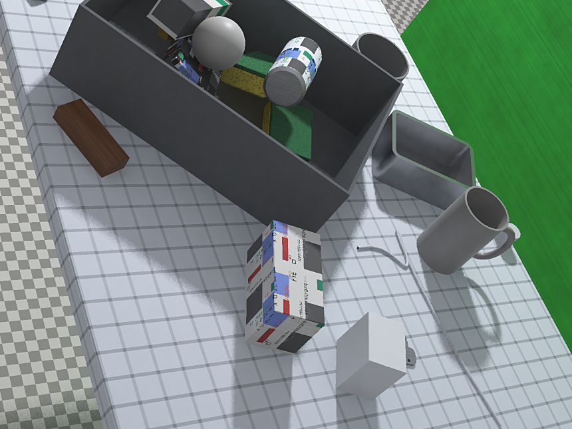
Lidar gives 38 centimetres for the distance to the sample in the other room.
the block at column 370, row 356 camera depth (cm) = 100.4
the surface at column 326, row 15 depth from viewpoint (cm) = 148.2
